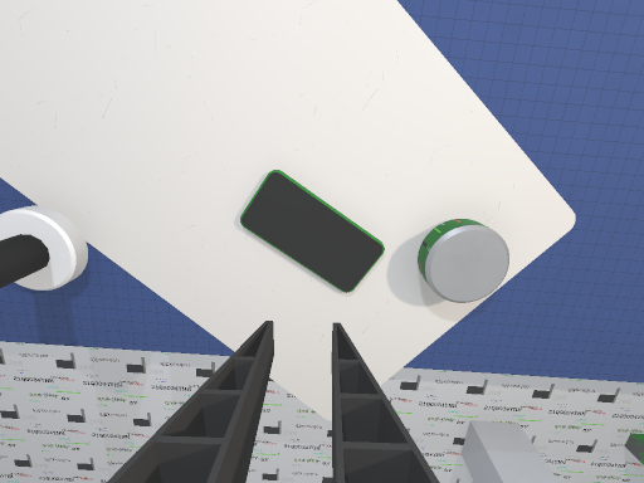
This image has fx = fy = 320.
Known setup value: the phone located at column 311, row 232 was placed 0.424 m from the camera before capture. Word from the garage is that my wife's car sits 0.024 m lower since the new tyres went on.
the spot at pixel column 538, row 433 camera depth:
2.012 m
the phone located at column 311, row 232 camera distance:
0.424 m
